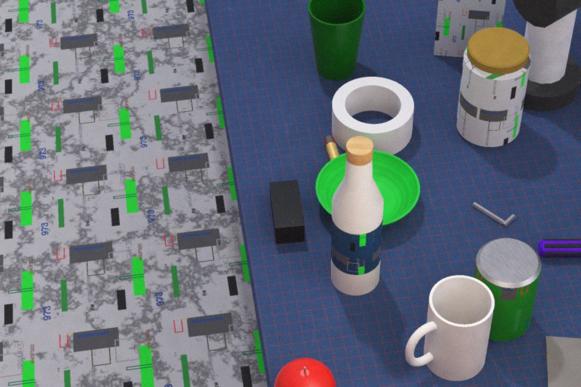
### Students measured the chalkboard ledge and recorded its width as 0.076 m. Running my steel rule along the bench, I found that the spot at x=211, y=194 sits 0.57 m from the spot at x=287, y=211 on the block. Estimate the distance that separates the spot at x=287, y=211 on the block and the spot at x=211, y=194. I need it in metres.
I get 0.57 m.

